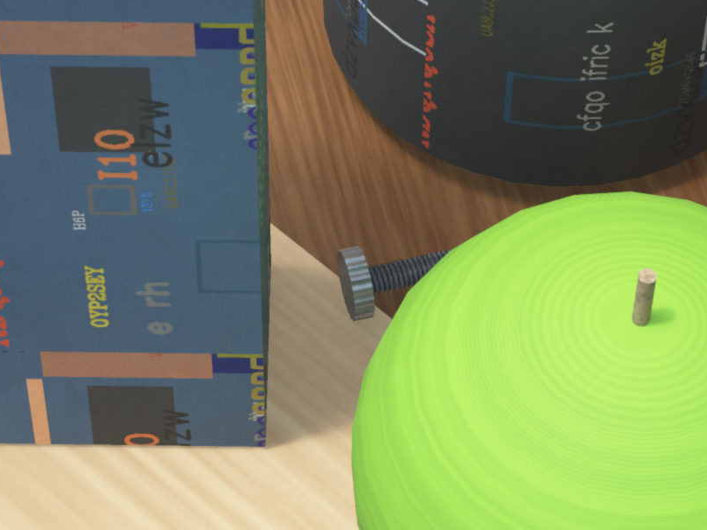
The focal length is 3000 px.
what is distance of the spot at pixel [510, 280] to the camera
approx. 42 centimeters
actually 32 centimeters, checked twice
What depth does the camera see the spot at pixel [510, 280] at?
32 centimeters
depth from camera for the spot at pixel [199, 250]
approx. 34 centimeters
